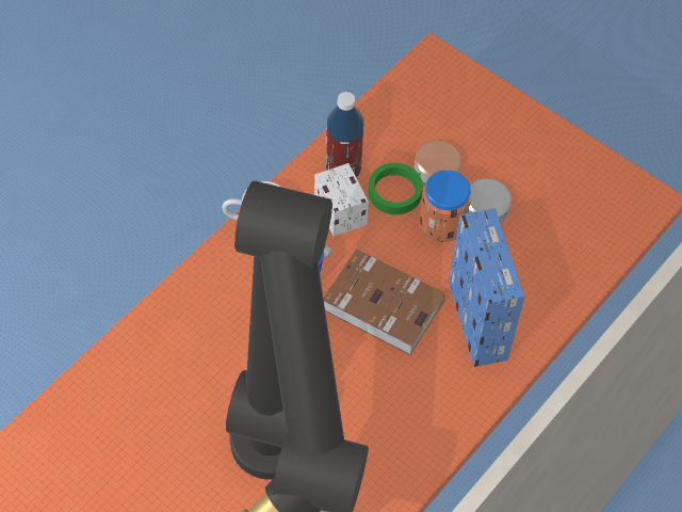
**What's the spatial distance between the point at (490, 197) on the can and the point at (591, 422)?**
0.6m.

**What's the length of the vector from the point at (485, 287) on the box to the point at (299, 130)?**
1.42m.

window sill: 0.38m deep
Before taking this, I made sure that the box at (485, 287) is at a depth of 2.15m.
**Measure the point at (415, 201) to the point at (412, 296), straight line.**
0.2m.

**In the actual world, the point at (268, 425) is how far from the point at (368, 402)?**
0.25m.

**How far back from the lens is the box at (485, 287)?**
2.15m.

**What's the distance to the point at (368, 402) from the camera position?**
2.28m.

